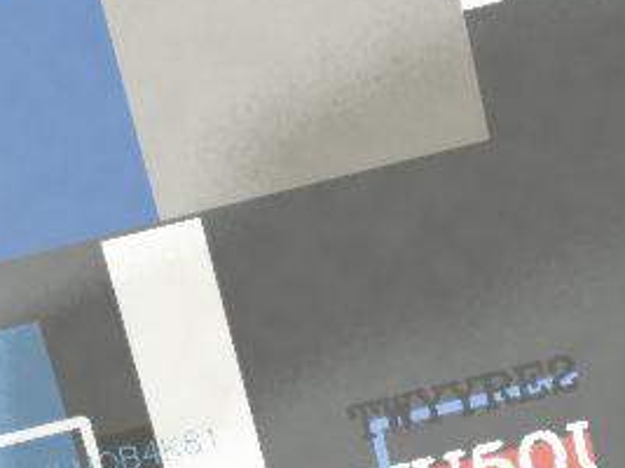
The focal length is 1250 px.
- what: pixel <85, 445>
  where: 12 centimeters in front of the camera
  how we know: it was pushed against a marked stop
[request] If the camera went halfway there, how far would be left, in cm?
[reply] 6 centimeters
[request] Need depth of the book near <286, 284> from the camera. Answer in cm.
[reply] Roughly 11.8 centimeters
